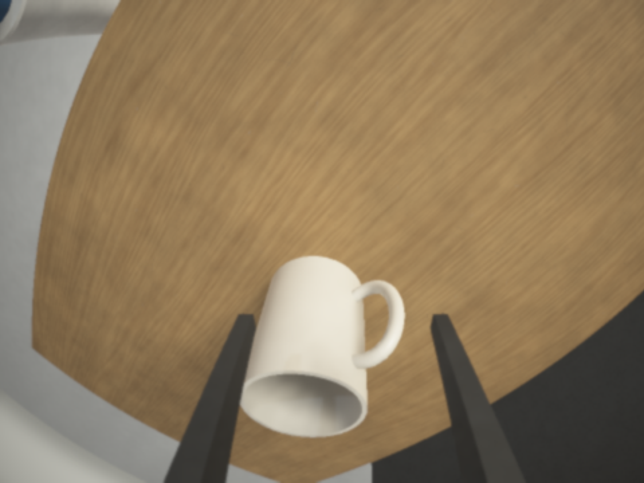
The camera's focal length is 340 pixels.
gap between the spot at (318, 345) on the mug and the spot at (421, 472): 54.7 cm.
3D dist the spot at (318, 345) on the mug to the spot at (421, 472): 54.7 cm
